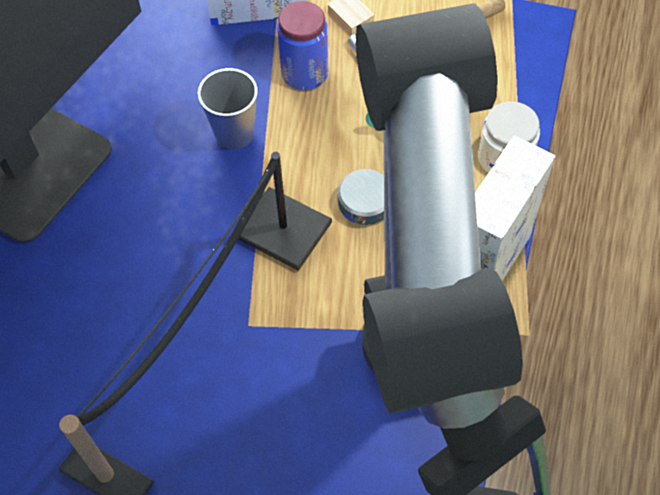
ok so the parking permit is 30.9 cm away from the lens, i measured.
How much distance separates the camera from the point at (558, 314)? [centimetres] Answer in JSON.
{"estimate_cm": 220.3}
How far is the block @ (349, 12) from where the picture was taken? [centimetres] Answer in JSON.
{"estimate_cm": 173.5}
